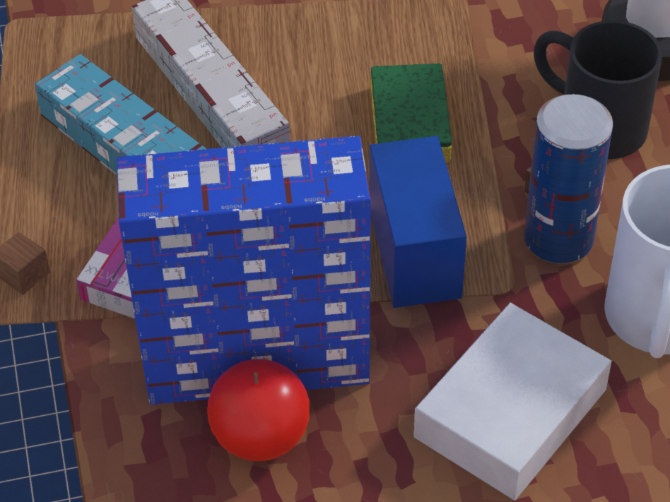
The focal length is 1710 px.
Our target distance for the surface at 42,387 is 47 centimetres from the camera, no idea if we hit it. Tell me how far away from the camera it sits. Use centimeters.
218.7

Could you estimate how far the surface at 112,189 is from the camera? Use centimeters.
133.8

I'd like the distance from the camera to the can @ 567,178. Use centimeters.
120.8

